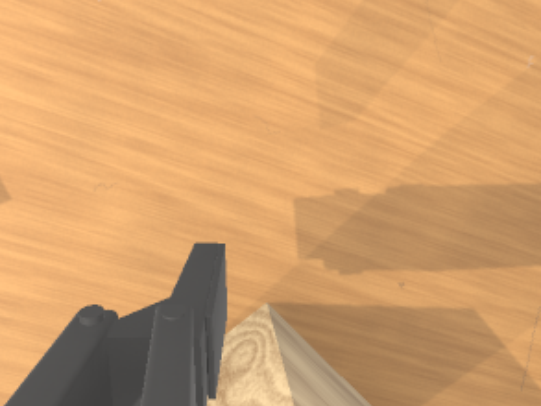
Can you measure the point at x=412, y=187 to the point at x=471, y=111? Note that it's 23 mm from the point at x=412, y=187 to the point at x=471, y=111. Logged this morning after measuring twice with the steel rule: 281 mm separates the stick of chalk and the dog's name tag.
Straight line: 23 mm.

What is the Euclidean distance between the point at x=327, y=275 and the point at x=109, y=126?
65 mm

